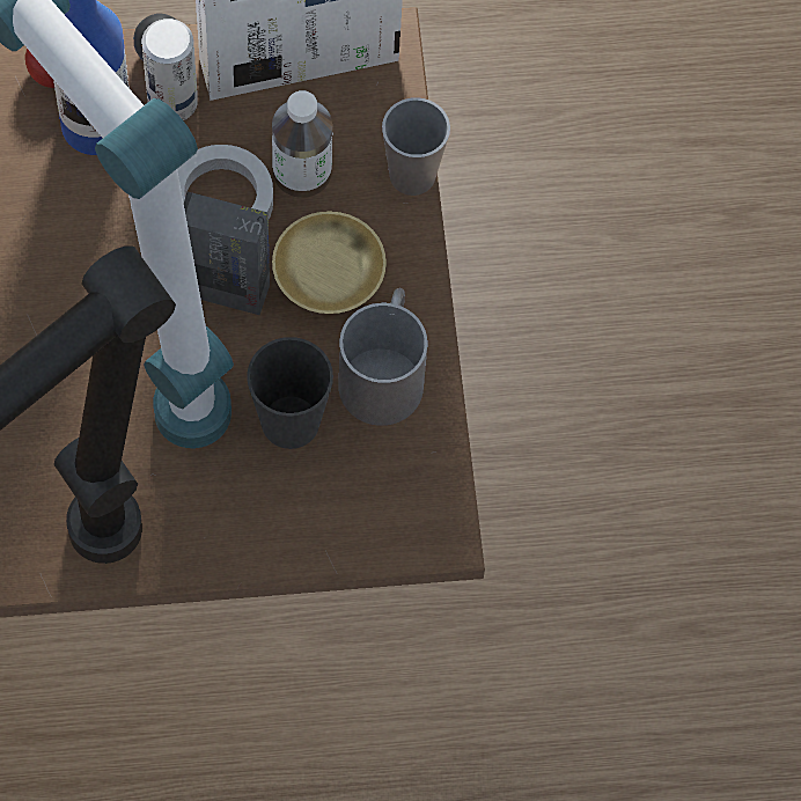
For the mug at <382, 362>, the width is 0.3 ft.
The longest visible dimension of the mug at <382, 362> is 0.4 ft.
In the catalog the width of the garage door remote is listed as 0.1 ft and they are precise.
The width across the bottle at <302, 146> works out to 0.2 ft.
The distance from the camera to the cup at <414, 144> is 9.9 ft.
